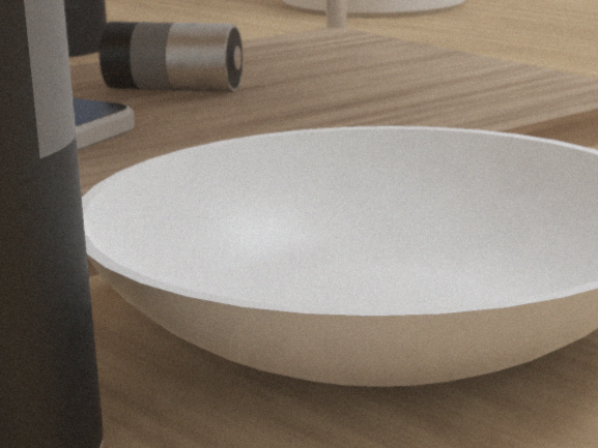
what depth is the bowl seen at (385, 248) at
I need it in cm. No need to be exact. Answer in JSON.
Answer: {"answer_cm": 36}
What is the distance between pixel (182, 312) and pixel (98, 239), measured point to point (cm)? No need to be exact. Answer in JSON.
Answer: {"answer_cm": 5}
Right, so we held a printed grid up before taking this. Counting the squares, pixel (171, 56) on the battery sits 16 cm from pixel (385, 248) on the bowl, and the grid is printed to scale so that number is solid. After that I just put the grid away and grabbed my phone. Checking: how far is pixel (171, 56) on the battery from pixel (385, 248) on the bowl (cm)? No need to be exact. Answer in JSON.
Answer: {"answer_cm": 16}
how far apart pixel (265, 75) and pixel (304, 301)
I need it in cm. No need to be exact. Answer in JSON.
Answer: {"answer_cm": 21}
